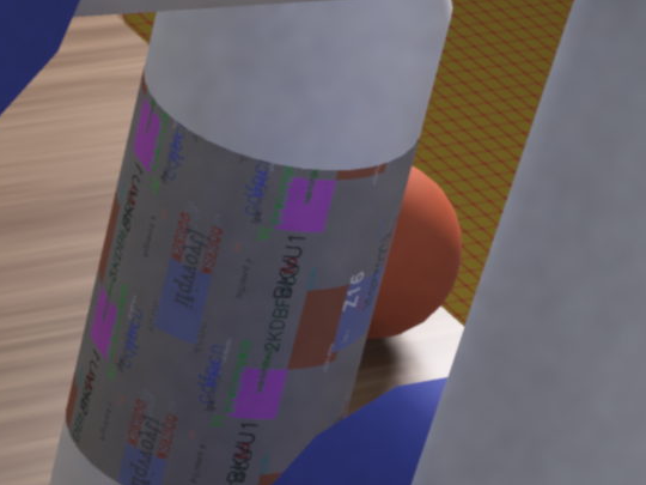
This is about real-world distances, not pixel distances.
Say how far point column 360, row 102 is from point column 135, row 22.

231.1 centimetres

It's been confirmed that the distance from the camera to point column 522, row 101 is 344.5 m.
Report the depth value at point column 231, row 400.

115.4 centimetres

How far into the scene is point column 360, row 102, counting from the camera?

111.3 centimetres

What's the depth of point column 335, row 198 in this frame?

112.7 centimetres

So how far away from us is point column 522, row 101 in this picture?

About 344.5 centimetres, going by the photo. Is 344.5 m a typo?

